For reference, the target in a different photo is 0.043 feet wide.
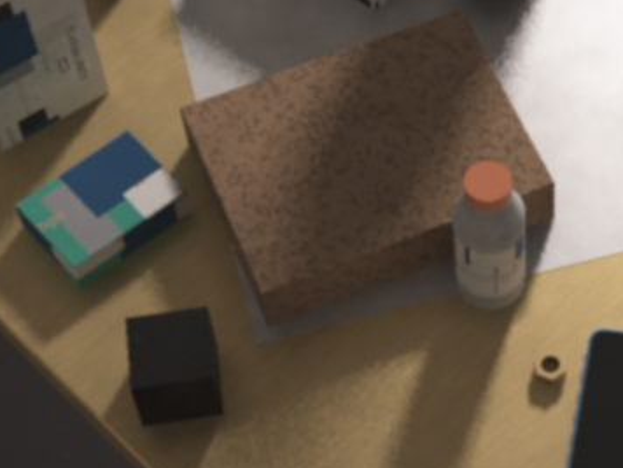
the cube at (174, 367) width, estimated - 0.2 feet
